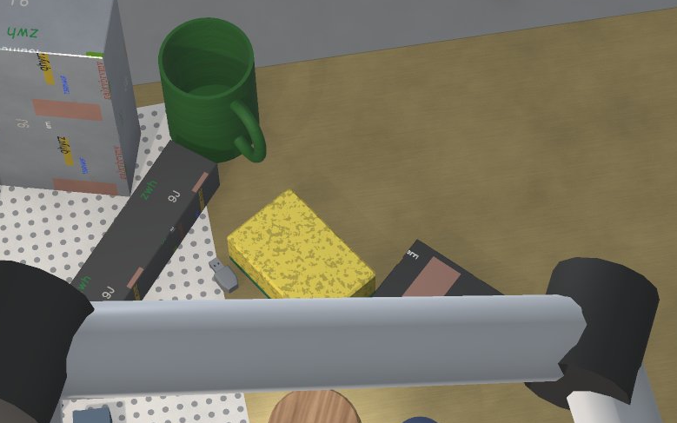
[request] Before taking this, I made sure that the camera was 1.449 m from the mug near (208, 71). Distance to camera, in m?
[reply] 1.449 m
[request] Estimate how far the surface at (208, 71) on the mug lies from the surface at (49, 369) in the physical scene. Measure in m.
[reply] About 0.642 m
